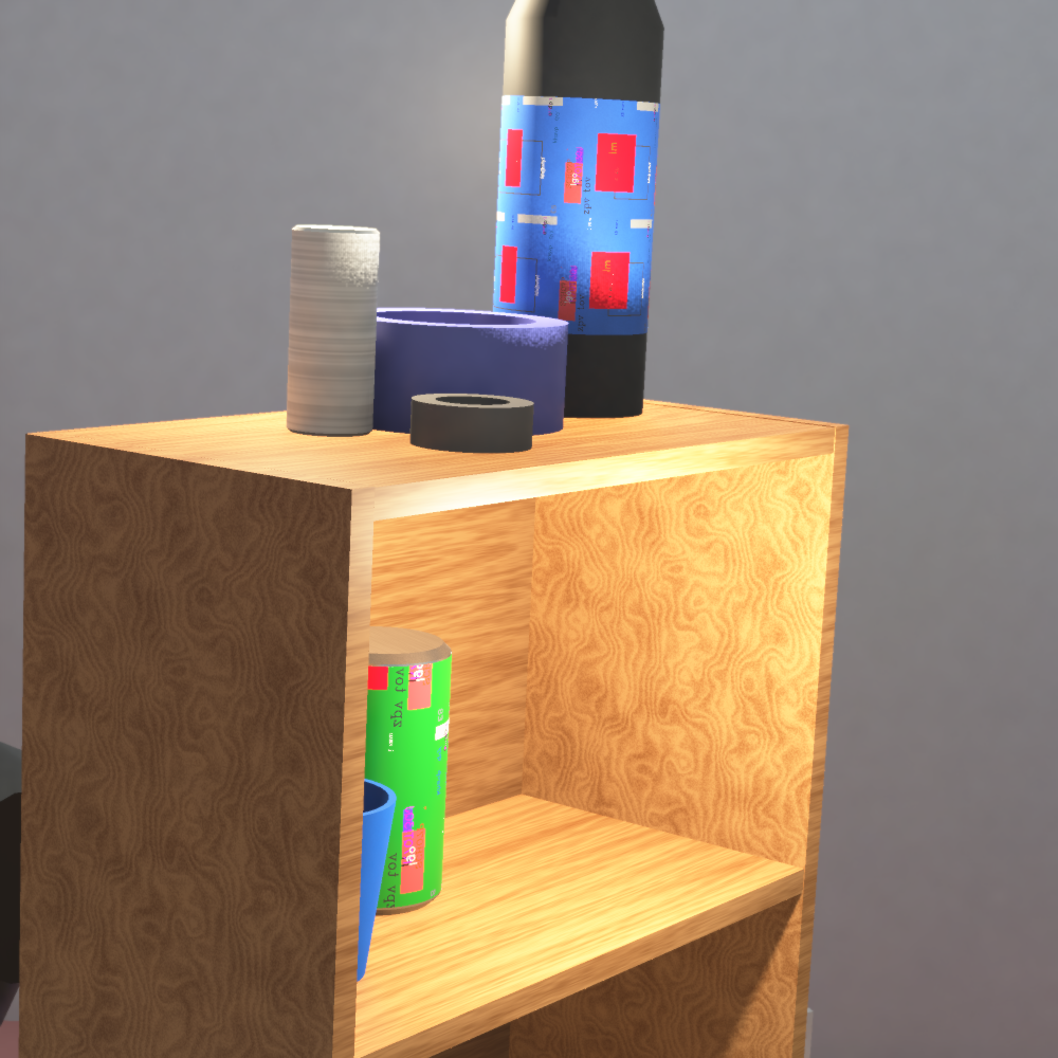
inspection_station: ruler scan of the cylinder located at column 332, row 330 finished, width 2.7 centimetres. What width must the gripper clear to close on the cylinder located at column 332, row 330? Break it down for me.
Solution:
Actual size = 2.7 cm, as given
There's nothing to calculate: the width is 2.7 cm.
